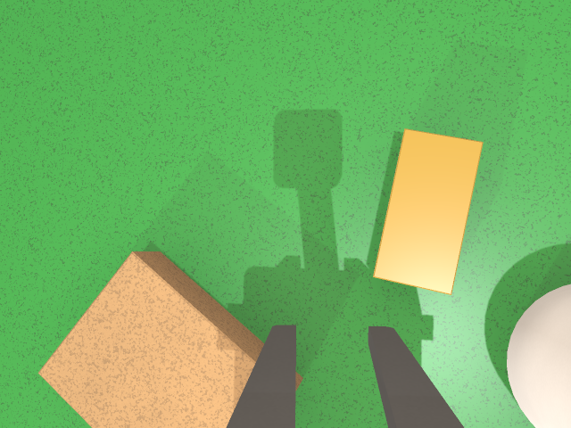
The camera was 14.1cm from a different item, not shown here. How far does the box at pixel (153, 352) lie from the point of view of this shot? Around 21.9cm
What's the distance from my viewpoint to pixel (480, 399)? Around 22.2cm
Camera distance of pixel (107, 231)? Around 26.2cm
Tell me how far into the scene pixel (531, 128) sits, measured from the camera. Around 22.7cm
